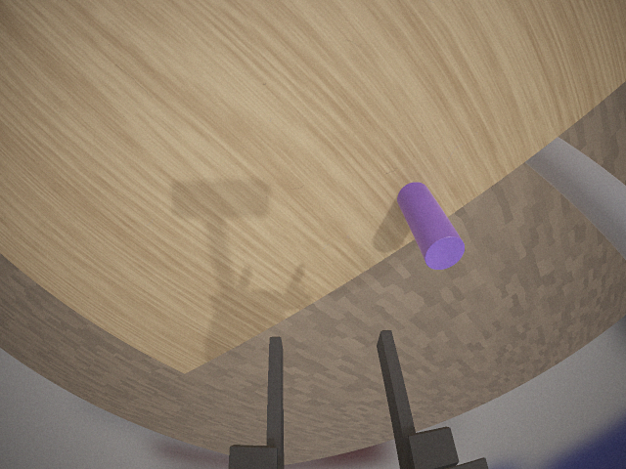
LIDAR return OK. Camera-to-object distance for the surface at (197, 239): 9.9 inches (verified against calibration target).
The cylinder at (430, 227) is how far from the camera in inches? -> 7.3 inches
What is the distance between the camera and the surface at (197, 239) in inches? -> 9.9 inches
